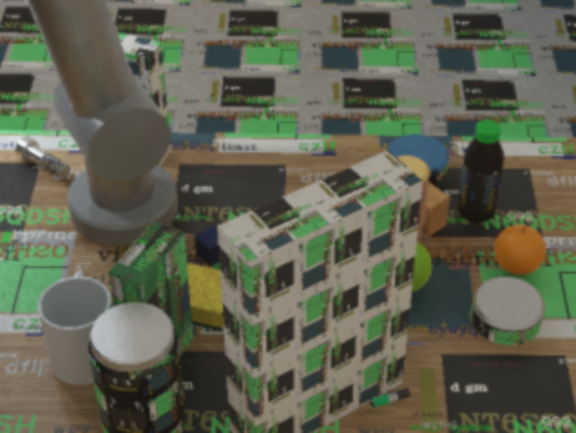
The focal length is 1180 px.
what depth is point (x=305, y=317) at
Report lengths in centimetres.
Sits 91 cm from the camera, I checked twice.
91
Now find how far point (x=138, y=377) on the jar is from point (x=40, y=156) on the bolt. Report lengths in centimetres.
41.1
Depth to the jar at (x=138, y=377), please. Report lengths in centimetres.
93
